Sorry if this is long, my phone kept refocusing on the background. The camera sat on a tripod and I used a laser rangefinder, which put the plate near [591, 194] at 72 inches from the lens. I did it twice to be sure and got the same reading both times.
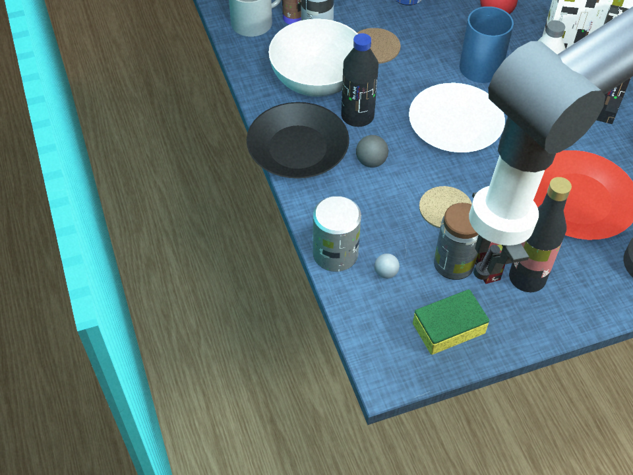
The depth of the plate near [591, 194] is 72 inches.
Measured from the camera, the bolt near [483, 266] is 47.4 inches away.
